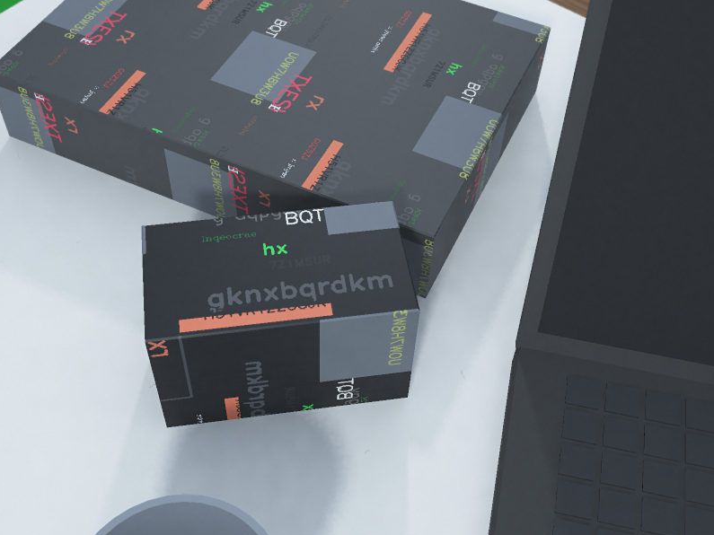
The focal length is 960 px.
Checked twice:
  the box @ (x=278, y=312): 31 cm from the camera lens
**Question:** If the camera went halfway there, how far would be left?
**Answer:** 15.5 cm

